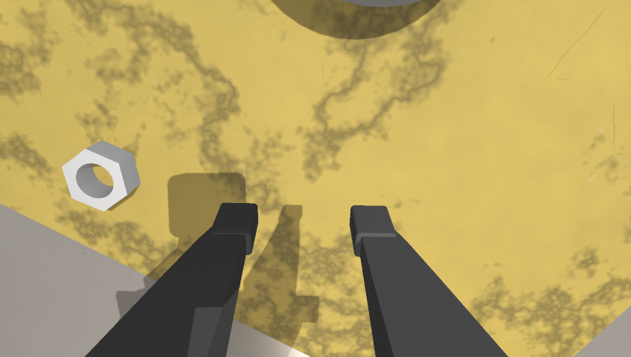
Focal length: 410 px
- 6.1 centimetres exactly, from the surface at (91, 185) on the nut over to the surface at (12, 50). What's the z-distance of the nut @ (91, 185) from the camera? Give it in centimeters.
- 17.6 centimetres
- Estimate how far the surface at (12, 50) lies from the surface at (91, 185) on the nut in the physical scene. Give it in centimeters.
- 6.1 centimetres
